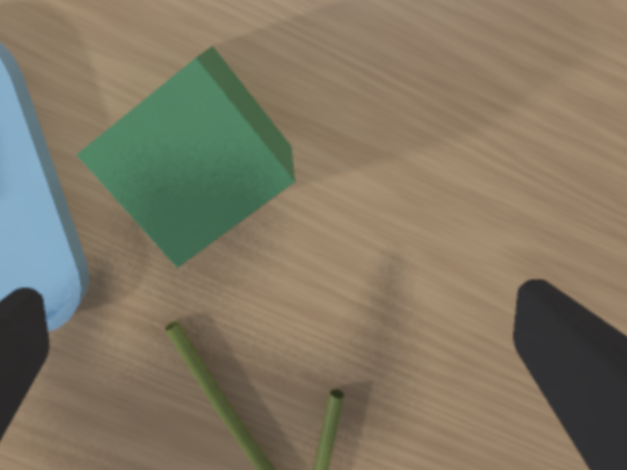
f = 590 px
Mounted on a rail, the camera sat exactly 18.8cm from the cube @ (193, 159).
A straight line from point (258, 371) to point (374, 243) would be 8.1cm long.
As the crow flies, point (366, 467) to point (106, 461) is 12.6cm.
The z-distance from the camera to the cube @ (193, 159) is 18.8cm.
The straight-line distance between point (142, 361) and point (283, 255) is 8.3cm.
